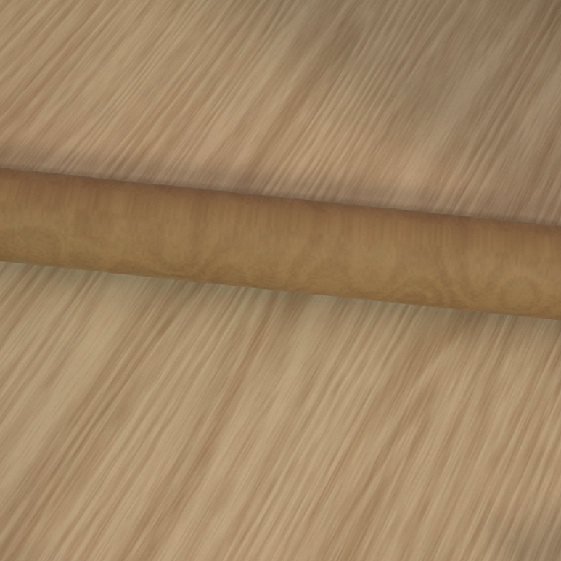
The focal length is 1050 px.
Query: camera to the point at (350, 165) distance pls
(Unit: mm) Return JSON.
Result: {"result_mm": 309}
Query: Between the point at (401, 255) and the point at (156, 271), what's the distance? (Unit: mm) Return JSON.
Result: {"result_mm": 64}
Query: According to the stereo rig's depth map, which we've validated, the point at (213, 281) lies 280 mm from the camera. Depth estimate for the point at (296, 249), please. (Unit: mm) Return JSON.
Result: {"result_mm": 269}
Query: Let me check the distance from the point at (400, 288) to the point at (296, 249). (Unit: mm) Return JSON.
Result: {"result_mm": 29}
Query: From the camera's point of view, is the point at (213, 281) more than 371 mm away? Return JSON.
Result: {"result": false}
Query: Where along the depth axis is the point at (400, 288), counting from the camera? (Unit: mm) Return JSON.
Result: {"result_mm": 272}
